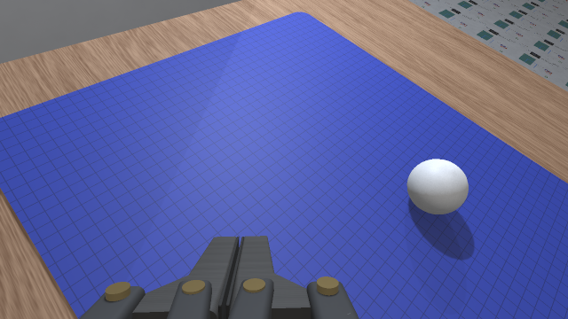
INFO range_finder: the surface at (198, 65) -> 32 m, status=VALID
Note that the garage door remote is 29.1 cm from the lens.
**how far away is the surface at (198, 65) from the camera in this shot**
It looks closer to 32 cm, so I'd double-check that 32 m.

